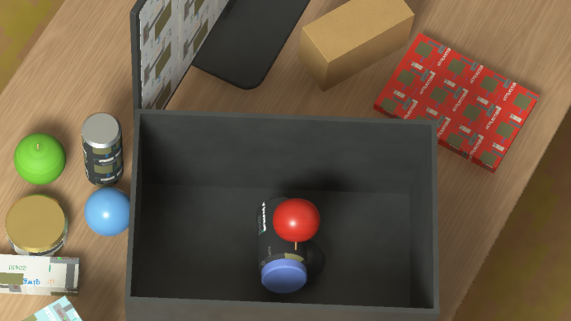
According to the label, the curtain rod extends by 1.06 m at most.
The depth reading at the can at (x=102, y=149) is 2.33 m.
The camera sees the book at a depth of 2.48 m.
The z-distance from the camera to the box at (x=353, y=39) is 2.44 m.
